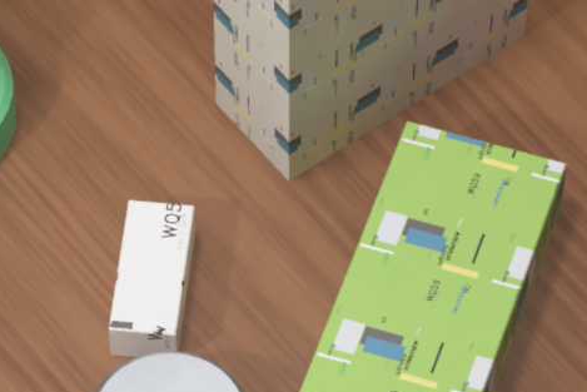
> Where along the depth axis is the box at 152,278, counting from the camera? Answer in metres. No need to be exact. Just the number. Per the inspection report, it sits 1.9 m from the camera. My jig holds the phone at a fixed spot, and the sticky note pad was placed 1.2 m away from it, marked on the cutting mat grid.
1.9
